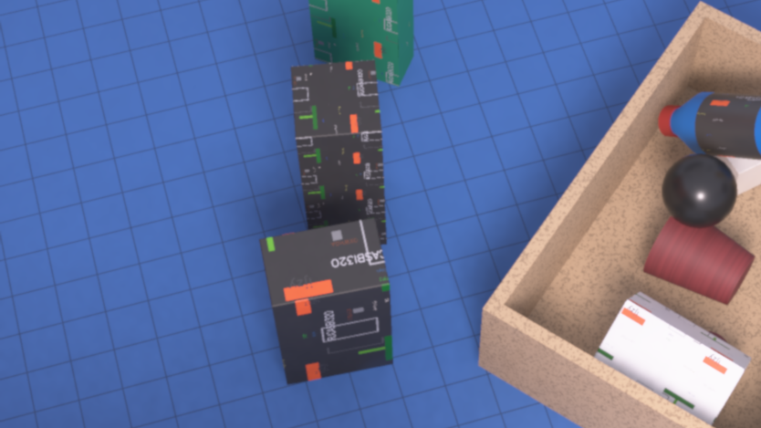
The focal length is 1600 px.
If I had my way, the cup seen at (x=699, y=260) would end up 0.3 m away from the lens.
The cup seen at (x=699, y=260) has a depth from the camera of 1.4 m.
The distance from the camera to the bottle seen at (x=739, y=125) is 1.4 m.
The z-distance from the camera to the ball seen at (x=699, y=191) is 1.4 m.
